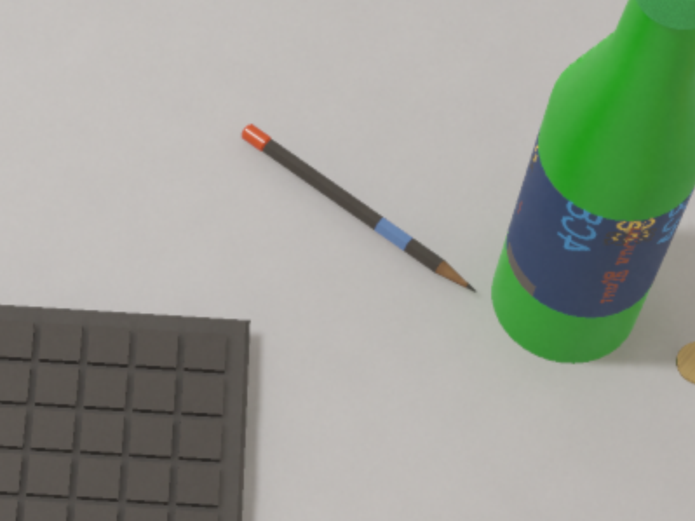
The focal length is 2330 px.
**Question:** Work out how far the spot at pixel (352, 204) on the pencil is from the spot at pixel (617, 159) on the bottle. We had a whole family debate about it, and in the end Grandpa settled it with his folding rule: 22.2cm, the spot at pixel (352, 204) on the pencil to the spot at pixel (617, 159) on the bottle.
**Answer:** From the spot at pixel (352, 204) on the pencil to the spot at pixel (617, 159) on the bottle it is 22.2cm.

